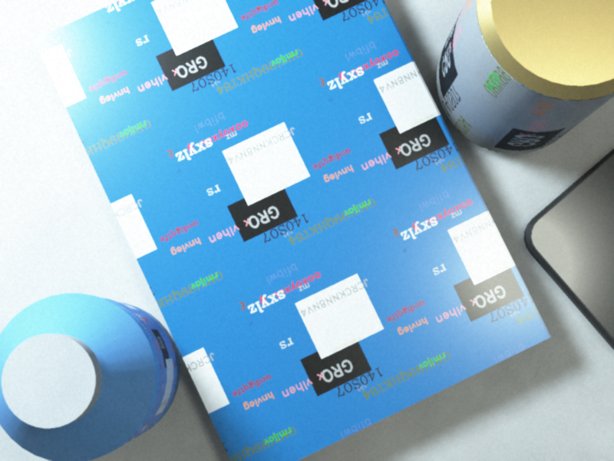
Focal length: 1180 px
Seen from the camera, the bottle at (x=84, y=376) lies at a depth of 38 centimetres.
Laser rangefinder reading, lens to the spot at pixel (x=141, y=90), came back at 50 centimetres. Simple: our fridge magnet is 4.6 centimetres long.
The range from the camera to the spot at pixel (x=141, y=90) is 50 centimetres.
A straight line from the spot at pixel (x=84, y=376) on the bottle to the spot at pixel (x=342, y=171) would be 16 centimetres long.
